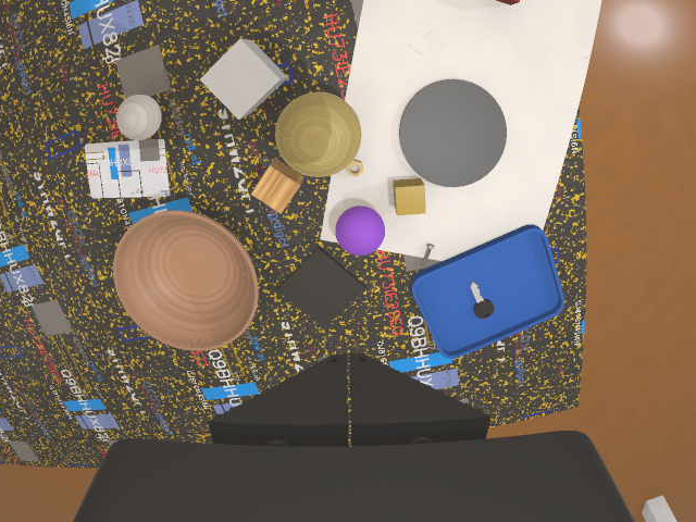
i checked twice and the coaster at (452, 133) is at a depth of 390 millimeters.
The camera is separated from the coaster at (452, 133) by 390 millimeters.
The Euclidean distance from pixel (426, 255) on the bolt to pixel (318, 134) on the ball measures 165 millimeters.
